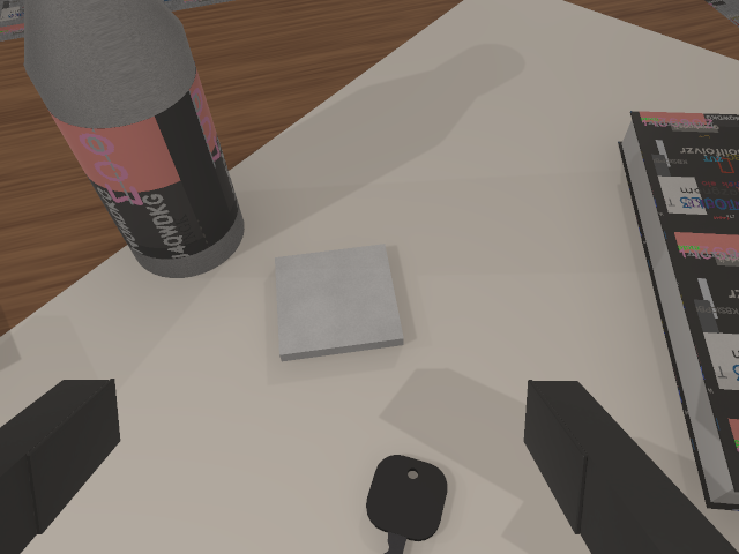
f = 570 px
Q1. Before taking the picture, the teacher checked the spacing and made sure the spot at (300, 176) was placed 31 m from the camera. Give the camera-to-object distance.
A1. It looks closer to 31cm, so I'd double-check that 31 m.

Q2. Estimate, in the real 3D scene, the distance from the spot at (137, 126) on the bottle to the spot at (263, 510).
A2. approx. 14.6cm

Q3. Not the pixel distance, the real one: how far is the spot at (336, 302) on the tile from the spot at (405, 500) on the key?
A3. approx. 8.9cm

